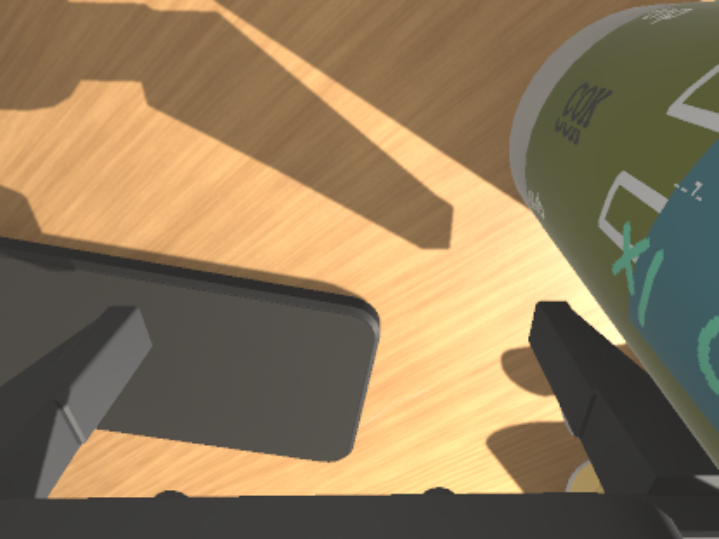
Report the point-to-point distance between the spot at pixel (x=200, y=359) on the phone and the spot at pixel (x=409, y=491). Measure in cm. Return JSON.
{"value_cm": 10.5}
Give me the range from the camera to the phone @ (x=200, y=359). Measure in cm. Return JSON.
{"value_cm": 13.4}
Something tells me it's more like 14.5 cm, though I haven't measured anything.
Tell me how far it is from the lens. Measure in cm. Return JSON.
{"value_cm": 13.4}
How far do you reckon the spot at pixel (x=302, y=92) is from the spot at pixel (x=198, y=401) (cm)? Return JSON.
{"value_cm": 10.4}
